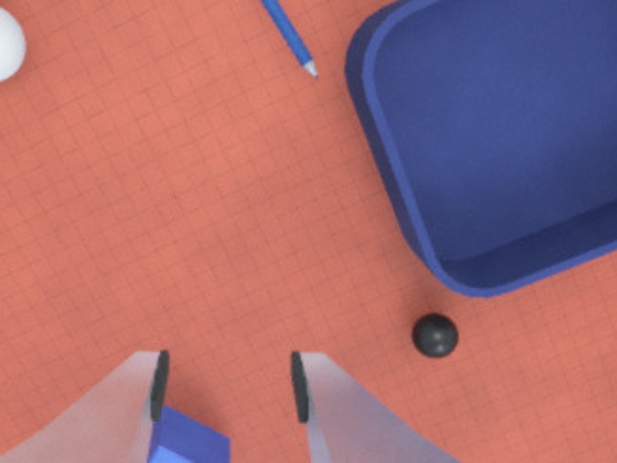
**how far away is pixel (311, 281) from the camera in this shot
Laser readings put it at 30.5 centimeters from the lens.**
30.5 centimeters

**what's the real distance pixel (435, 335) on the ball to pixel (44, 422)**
17.9 centimeters

